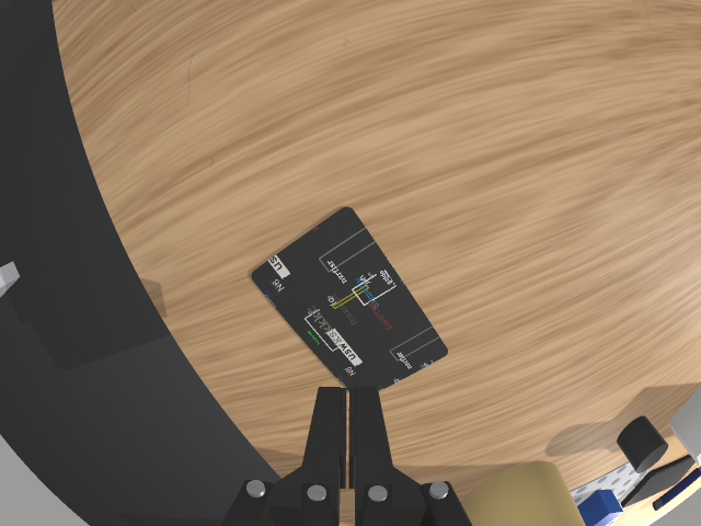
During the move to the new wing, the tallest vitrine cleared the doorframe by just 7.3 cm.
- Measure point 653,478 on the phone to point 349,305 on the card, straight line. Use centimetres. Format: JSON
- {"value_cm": 42}
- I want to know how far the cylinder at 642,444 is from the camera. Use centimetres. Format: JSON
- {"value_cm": 15}
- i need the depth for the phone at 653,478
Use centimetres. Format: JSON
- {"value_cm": 20}
